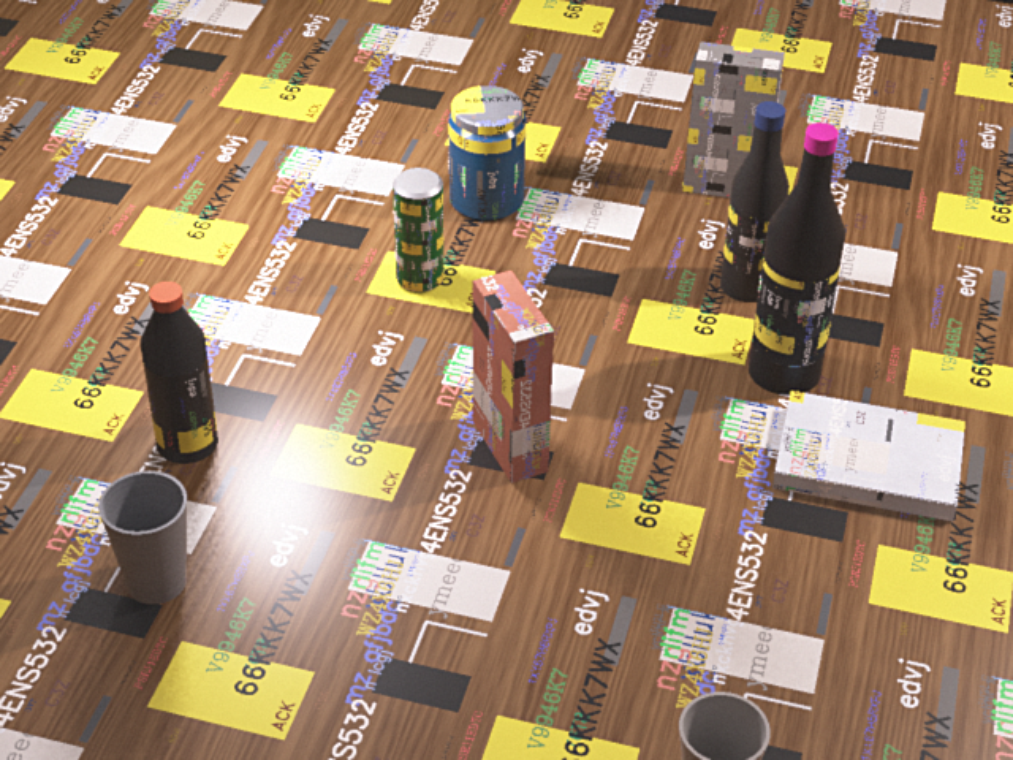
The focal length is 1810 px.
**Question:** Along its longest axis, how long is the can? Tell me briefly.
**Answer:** Around 0.14 meters long.

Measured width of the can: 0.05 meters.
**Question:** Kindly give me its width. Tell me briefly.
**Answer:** 0.05 meters wide.

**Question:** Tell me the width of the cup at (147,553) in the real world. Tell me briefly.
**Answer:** 0.07 meters wide.

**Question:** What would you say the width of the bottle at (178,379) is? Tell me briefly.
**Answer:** 0.06 meters wide.

